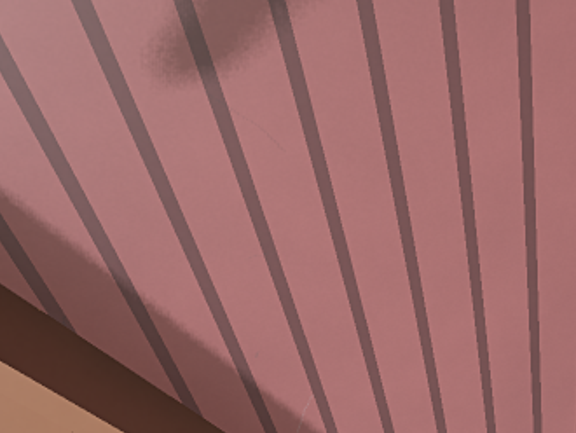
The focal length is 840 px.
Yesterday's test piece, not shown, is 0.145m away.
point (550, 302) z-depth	0.222m
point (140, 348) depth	0.195m
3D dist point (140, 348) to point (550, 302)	0.107m
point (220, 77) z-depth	0.154m
